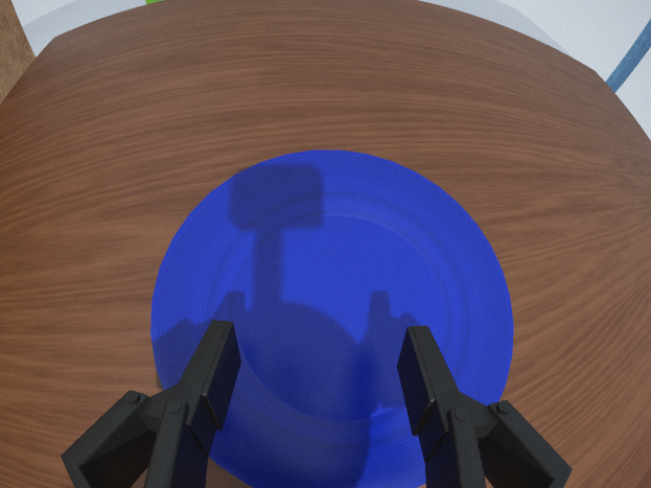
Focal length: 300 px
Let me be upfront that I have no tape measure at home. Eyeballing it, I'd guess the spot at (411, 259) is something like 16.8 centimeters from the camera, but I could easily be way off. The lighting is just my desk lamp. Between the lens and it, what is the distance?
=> 17.4 centimeters
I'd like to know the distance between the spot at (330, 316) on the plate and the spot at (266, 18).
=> 37.6 centimeters
